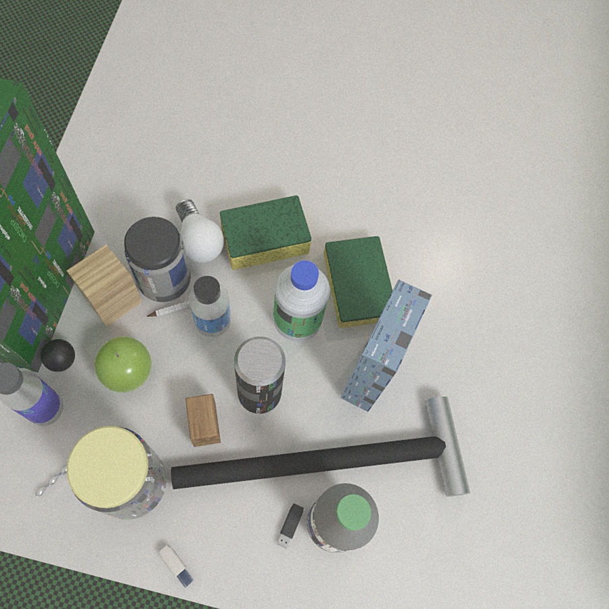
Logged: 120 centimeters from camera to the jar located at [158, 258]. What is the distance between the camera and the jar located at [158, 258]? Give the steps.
Distance ~ 120.0 cm (given)
Answer: 120.0 cm
